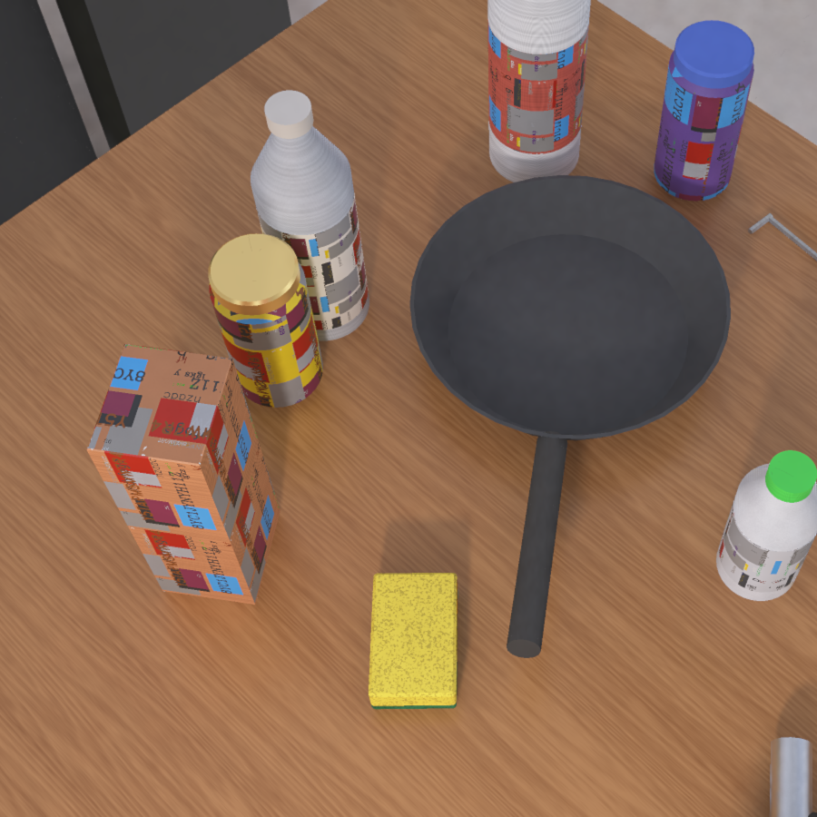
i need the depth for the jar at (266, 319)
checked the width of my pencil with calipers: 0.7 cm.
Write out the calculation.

Actual size ~ 6.3 cm
Opposite edges: (220, 331), (310, 309)
Apparent size = sqrt((310 - 220)**2 + (331 - 309)**2) = 93 px
Focal length ~ 1370 px
Distance = focal length * actual size / apparent size = 1370 * 6.3 / 93 = 92.8 cm
